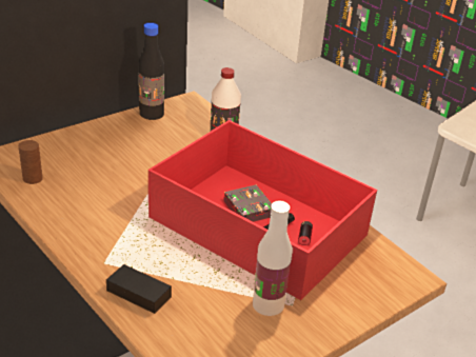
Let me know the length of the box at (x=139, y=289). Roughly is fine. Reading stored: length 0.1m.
0.1m.

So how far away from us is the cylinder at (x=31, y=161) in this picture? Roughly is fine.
1.4m.

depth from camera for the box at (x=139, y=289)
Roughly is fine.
1.2m.

